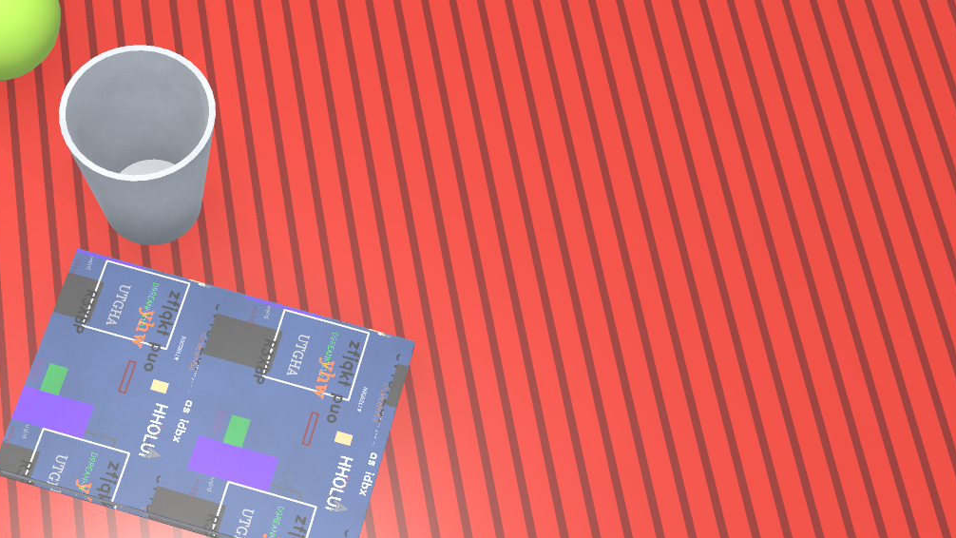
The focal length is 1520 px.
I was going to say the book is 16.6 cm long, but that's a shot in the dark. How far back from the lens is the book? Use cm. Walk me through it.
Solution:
True size ≈ 17.5 cm
Endpoints: (35, 358), (381, 459)
Apparent size = √((381 − 35)² + (459 − 358)²) = 360 px
Distance = focal length × true size / apparent size = 1520 × 17.5 / 360 = 73.9 cm
